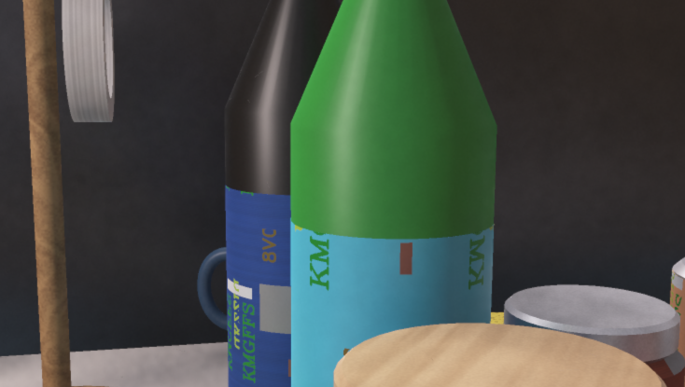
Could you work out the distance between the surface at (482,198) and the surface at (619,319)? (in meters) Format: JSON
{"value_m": 0.083}
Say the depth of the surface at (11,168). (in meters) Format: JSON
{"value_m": 0.733}
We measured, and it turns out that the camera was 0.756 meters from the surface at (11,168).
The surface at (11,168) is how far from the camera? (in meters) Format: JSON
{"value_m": 0.756}
